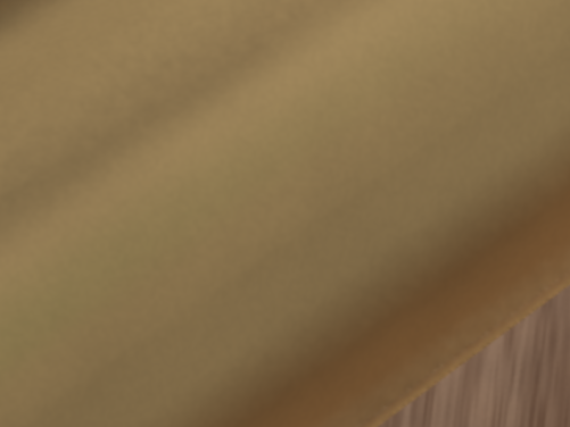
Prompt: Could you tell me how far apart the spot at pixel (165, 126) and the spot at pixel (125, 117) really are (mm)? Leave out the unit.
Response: 5

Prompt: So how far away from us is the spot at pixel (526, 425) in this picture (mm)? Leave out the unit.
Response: 1061

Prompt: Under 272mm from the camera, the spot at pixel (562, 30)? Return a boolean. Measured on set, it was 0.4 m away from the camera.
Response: False

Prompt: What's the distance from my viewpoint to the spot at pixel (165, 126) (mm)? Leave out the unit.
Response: 376

